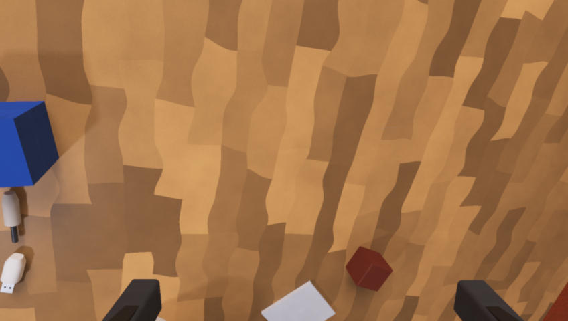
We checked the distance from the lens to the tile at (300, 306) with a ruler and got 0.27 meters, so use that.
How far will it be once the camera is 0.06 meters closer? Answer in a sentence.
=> Going by the figure you gave, it's 0.21 meters.
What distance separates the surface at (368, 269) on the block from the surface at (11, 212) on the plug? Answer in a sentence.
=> It comes to 0.229 meters.
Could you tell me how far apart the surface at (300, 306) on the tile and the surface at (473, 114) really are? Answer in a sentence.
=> I get 0.201 meters.
